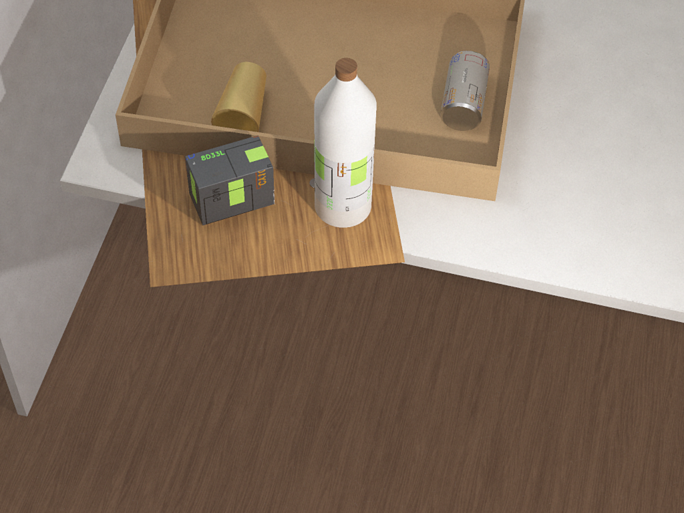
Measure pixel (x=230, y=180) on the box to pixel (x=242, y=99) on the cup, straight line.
Approx. 0.2 m.

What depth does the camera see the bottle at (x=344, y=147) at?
Approx. 2 m.

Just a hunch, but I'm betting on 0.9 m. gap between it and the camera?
Approx. 2 m.

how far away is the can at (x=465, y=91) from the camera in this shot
Approx. 2.2 m.

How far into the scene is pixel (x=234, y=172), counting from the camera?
Approx. 2.1 m.

